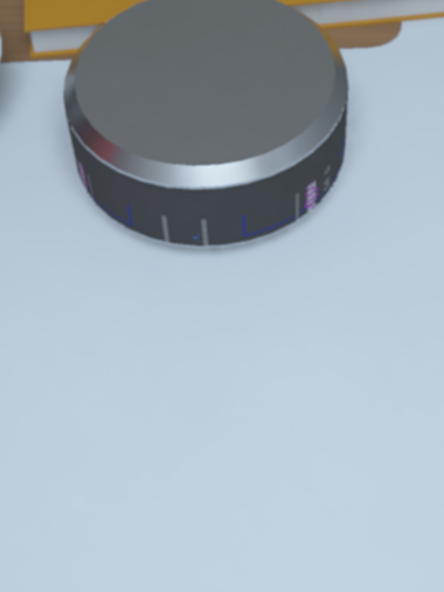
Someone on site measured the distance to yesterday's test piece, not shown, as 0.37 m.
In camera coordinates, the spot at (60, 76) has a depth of 0.39 m.
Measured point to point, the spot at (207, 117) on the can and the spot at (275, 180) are 0.027 m apart.
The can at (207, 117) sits 0.326 m from the camera.
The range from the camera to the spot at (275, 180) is 0.32 m.
